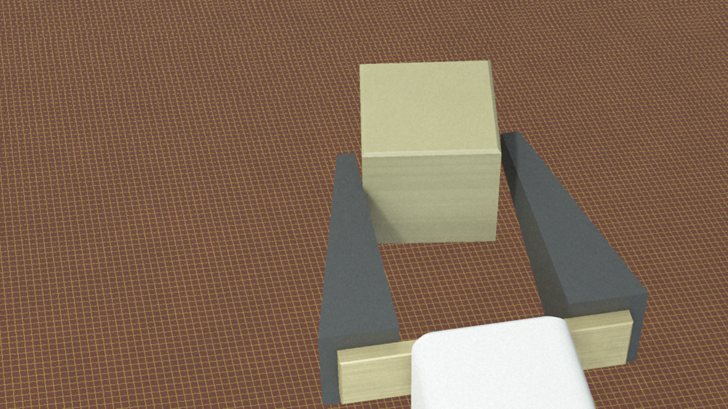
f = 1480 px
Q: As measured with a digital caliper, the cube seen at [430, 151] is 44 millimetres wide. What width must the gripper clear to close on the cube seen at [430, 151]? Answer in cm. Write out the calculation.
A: Real span = 4.4 cm (given)
There's nothing to calculate: the width is 4.4 cm.
